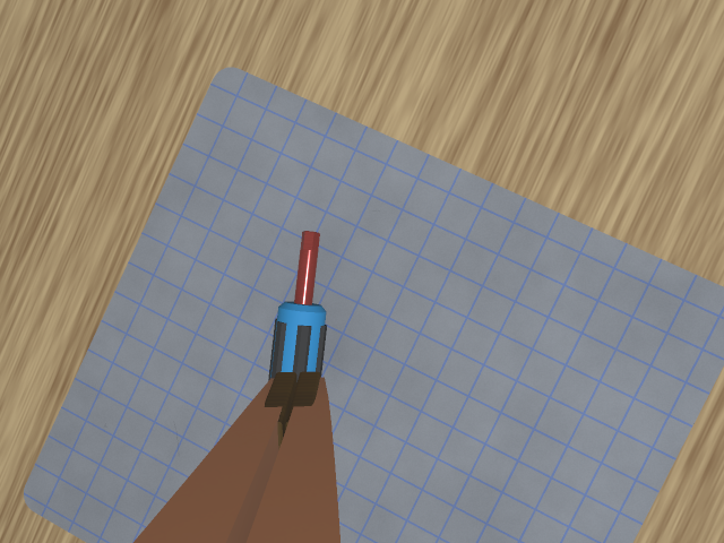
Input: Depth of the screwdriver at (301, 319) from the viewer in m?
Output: 0.225m
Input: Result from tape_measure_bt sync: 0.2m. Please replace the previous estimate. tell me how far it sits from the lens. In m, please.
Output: 0.2m
